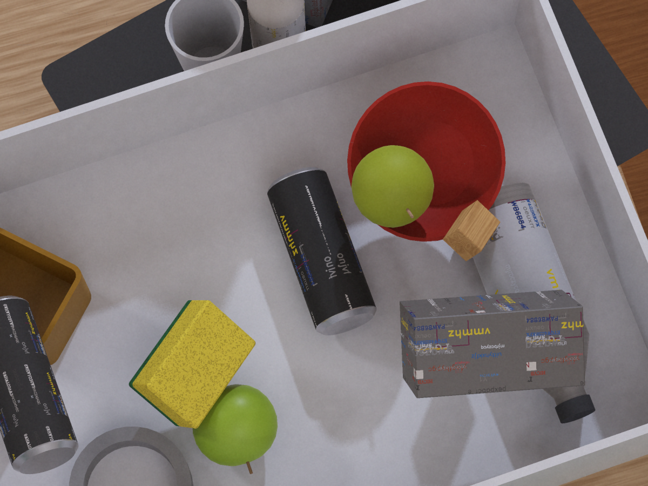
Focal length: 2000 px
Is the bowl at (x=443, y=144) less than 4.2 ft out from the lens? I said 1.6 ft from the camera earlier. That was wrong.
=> nope
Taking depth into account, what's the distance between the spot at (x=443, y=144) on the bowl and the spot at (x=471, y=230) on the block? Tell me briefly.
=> The distance is about 0.3 ft.
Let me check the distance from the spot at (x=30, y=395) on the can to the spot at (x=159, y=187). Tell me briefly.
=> It comes to 0.8 ft.
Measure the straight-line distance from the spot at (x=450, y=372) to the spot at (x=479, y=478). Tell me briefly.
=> Approximately 0.5 ft.
